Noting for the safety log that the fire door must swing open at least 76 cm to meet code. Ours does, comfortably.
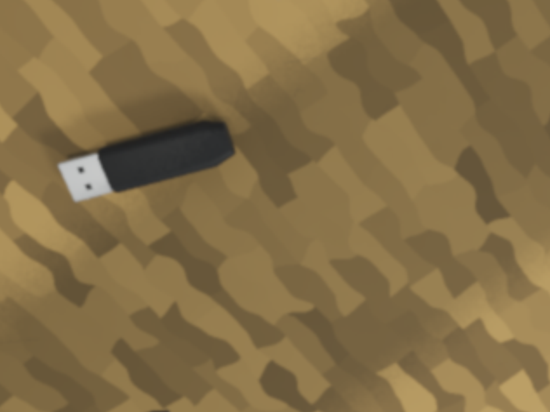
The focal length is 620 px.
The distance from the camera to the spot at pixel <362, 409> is 22 cm.
